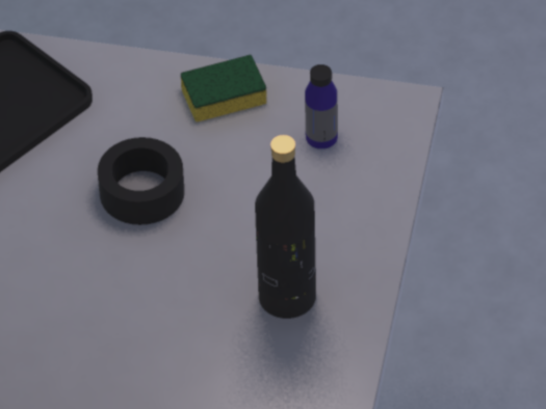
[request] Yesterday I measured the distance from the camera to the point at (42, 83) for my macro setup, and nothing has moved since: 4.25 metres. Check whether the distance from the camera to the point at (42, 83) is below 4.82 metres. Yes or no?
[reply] Yes
